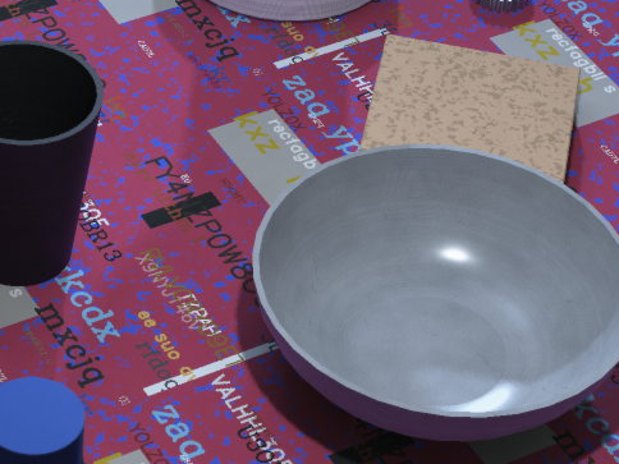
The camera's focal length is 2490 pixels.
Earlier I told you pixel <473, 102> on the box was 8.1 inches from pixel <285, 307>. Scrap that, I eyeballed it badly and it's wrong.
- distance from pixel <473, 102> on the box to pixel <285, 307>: 7.1 inches
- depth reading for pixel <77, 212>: 46.2 inches
